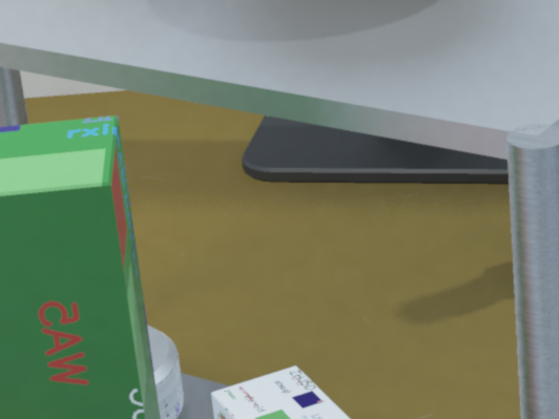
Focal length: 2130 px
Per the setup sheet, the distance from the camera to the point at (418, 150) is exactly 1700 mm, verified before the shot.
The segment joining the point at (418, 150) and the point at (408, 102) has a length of 881 mm.
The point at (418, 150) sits 1700 mm from the camera.
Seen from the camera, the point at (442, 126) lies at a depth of 804 mm.
